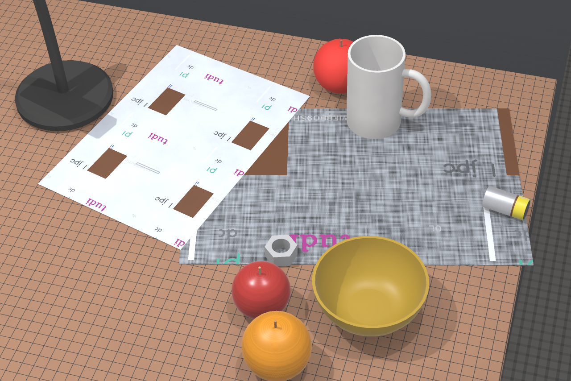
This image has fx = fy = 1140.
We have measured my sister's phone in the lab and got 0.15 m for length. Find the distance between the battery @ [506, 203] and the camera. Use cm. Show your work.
True size ≈ 5.2 cm
Edges: (484, 195), (527, 210)
Size in pixels = sqrt((527 - 484)^2 + (210 - 195)^2) = 46 px
Distance = focal length * true size / size in pixels = 1140 * 5.2 / 46 = 128.9 cm
